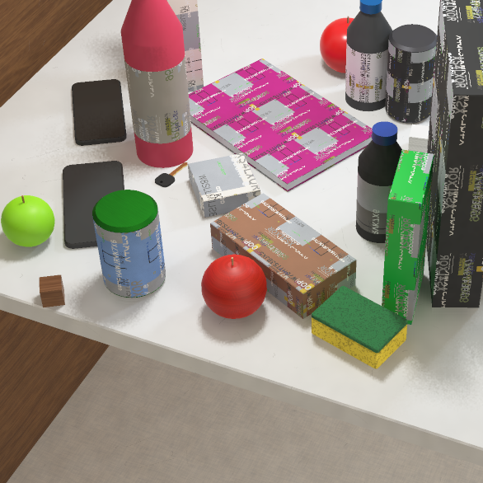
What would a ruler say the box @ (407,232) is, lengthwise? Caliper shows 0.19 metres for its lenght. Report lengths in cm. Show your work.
Physical size ≈ 19.0 cm, as given
Answer: 19.0 cm
